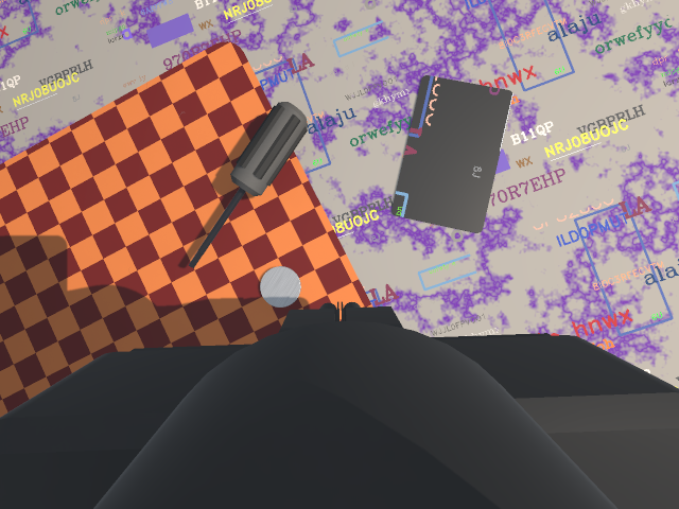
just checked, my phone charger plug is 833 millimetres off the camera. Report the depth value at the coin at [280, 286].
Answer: 190 millimetres.
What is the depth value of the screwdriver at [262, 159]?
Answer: 173 millimetres.
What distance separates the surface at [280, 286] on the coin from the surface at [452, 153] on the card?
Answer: 129 millimetres.
